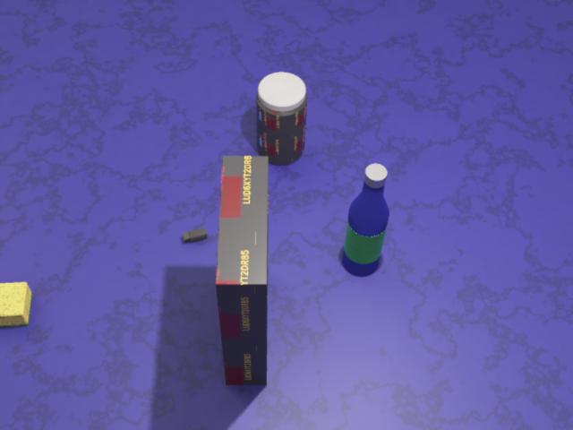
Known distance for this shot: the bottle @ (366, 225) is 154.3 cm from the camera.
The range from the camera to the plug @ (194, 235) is 172.2 cm.
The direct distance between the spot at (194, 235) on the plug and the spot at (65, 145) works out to 42 cm.
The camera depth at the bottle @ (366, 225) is 154.3 cm.
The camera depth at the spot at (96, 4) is 218.4 cm.
